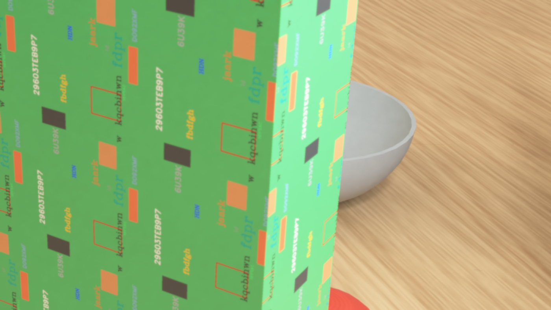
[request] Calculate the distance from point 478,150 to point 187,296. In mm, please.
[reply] 485 mm
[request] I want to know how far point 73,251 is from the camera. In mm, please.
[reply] 367 mm
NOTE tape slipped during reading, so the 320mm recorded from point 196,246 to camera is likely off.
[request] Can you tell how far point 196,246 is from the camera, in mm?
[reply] 338 mm
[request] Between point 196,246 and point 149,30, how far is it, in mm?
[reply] 74 mm
